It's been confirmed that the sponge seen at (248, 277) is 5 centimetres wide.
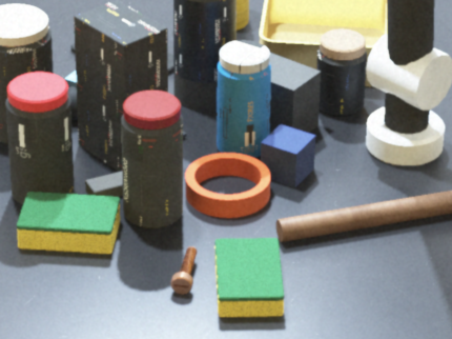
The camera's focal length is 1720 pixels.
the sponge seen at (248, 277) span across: 5 centimetres
